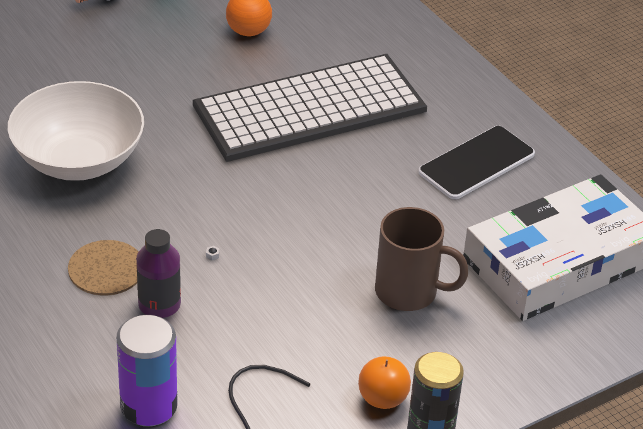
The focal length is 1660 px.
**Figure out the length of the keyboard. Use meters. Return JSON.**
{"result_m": 0.3}

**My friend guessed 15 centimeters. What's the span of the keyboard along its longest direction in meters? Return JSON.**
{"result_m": 0.3}

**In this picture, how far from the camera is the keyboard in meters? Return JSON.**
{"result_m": 2.31}

